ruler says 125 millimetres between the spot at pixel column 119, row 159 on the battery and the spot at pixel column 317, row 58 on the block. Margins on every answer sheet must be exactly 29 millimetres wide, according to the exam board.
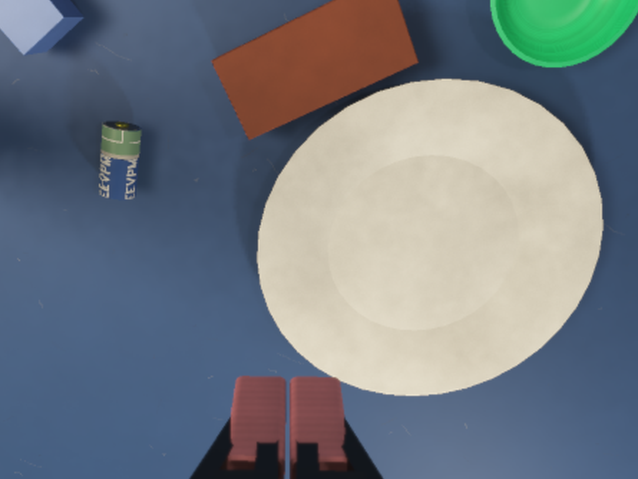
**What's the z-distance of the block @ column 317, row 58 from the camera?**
The depth is 286 millimetres.

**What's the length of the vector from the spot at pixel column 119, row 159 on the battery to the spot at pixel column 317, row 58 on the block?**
Straight line: 125 millimetres.

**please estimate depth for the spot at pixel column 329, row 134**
316 millimetres from the camera.

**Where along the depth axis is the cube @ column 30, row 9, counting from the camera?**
The depth is 271 millimetres.

